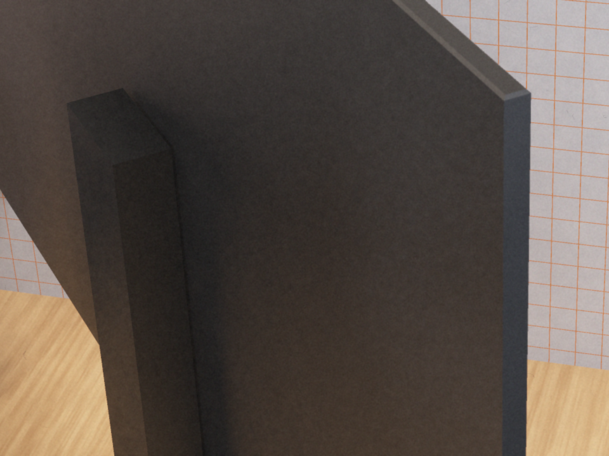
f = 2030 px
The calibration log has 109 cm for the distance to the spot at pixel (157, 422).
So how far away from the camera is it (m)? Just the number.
1.09

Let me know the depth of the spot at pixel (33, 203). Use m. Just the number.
1.355

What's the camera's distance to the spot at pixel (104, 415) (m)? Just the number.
1.384

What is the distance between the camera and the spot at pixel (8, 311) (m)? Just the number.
1.489

